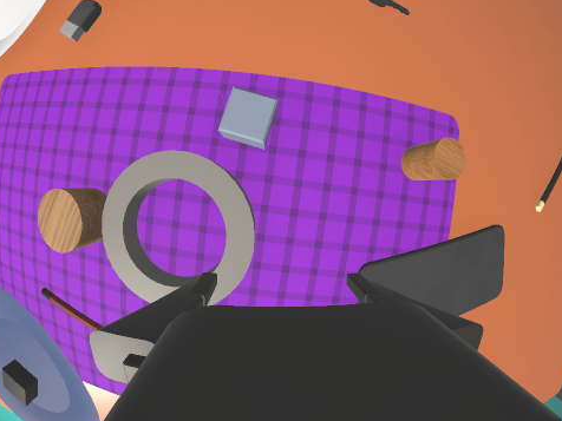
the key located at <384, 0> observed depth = 19.2 cm
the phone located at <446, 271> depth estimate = 20.9 cm
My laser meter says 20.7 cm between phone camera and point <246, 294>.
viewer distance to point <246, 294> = 20.7 cm
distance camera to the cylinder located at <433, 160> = 15.8 cm
